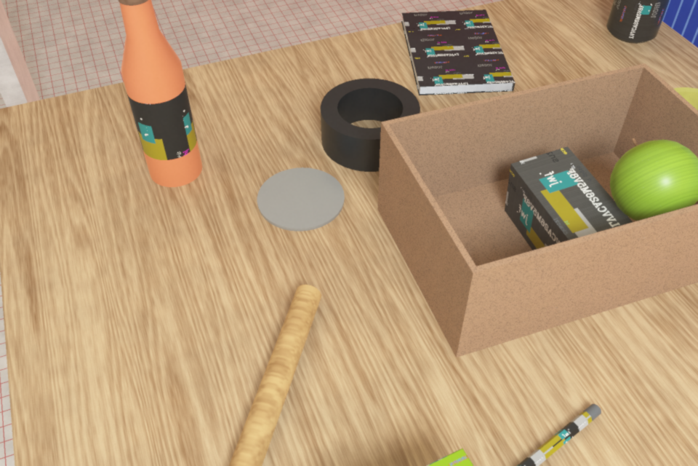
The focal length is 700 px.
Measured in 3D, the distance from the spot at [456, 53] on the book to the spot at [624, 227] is 44.3 cm.
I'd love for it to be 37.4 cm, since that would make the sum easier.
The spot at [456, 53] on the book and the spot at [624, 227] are 44.3 cm apart.
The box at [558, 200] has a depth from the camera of 67.1 cm.
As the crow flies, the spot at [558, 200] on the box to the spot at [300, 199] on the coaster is 27.3 cm.
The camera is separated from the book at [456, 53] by 94.6 cm.
